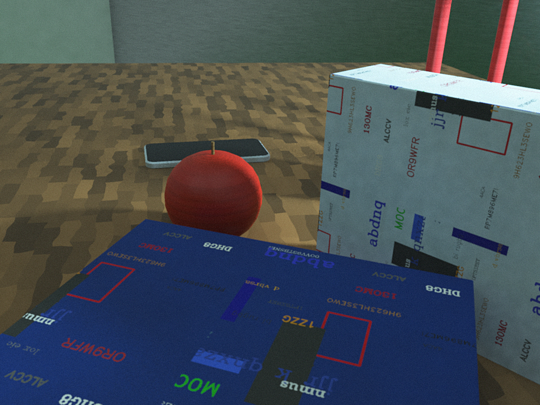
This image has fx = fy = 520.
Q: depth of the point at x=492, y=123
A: 264 mm
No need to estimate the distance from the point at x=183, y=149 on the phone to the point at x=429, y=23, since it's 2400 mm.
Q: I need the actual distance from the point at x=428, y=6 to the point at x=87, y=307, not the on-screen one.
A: 2751 mm
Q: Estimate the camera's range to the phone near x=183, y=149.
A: 620 mm
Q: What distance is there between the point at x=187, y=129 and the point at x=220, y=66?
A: 497 mm
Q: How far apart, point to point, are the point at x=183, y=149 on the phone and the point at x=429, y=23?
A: 2400 mm
